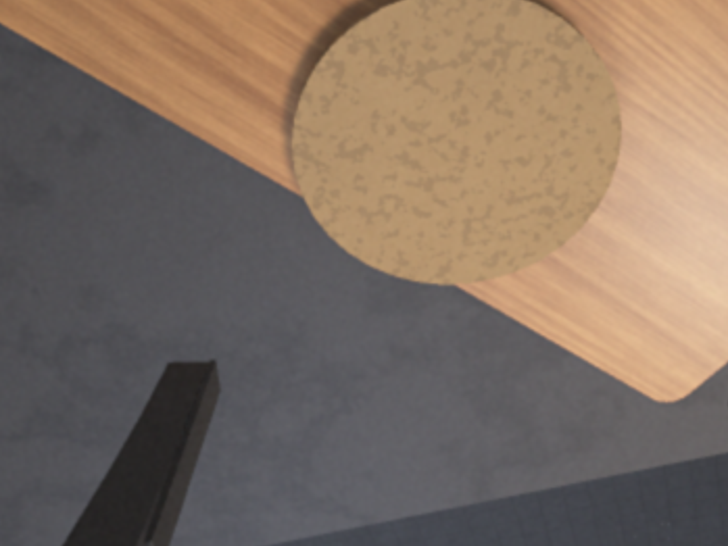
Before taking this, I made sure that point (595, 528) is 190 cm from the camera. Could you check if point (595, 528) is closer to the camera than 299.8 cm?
yes
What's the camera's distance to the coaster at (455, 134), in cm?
26.5 cm
